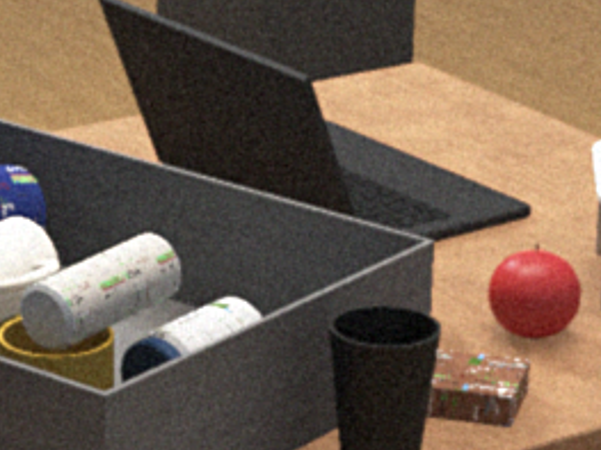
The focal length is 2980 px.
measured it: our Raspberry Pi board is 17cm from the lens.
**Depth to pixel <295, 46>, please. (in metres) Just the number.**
3.89

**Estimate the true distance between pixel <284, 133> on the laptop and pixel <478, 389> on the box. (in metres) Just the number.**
0.4

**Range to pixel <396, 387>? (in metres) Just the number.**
2.17

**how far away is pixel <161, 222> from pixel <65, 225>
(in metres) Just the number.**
0.11

